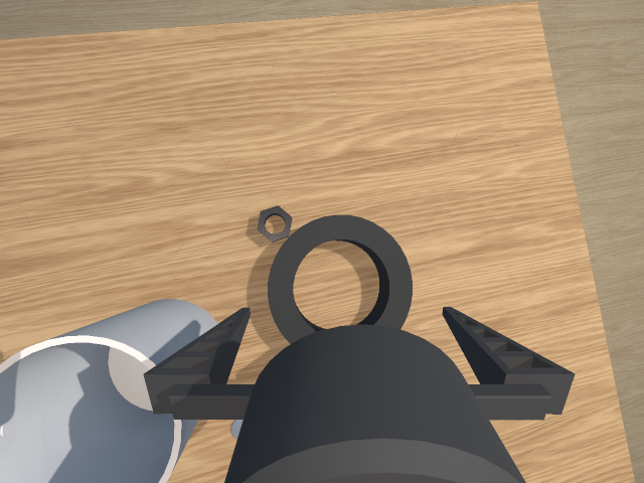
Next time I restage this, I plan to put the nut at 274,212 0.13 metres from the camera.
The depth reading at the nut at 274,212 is 0.23 metres.
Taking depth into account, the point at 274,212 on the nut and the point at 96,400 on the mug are 0.18 metres apart.
